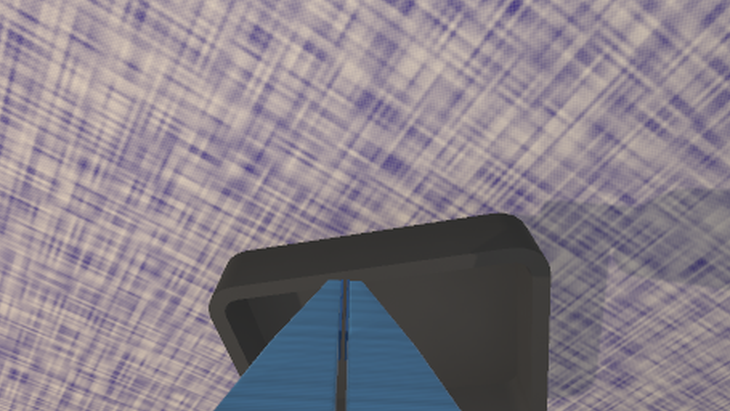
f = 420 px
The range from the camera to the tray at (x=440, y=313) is 202 millimetres.
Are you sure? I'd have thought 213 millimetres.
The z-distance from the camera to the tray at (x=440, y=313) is 202 millimetres.
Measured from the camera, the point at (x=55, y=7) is 135 millimetres away.
